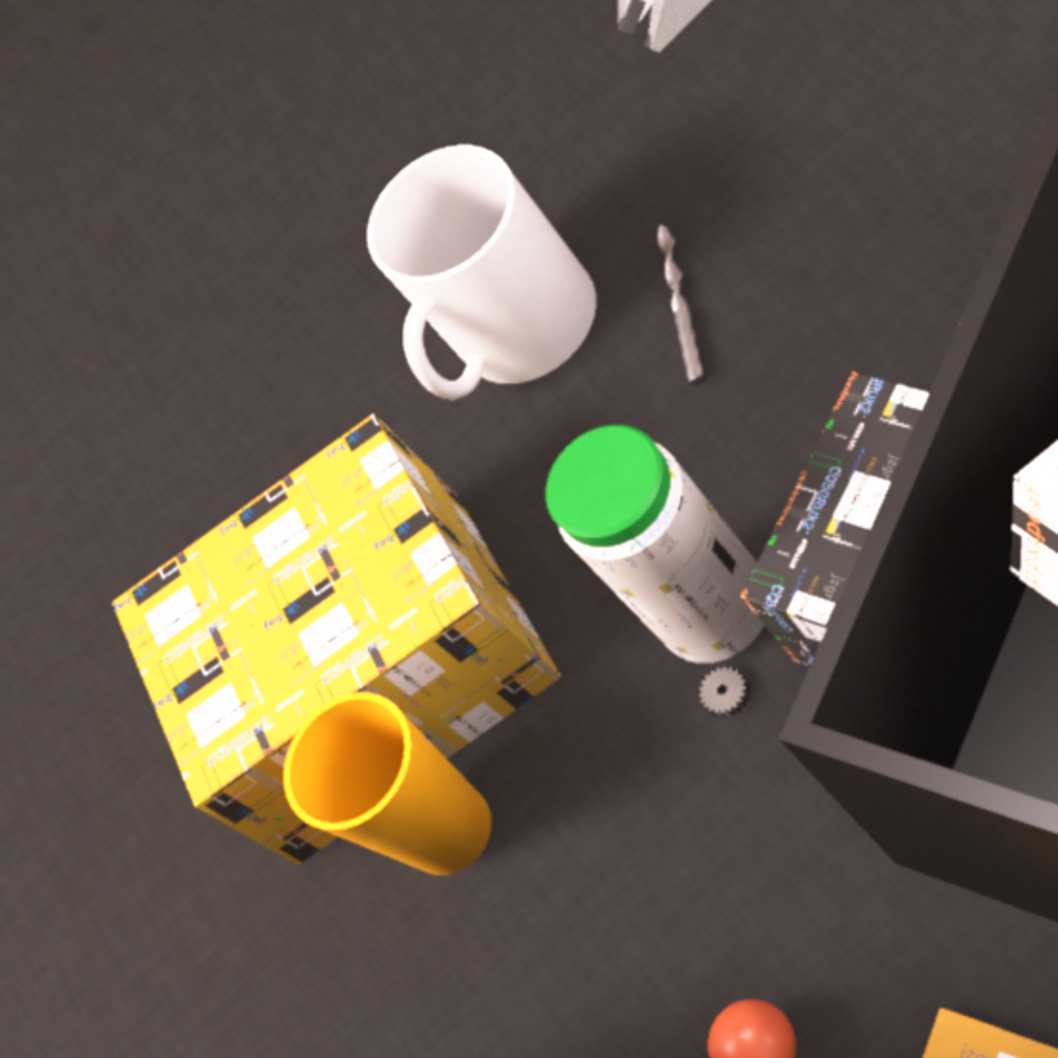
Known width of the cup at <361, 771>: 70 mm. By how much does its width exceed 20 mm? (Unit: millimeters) 50 mm
